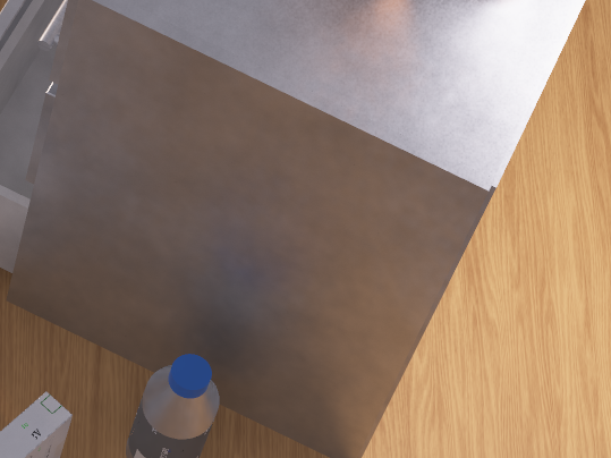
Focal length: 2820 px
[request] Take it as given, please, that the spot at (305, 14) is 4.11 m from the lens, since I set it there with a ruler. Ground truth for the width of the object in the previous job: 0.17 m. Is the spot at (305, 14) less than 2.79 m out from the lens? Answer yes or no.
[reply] No
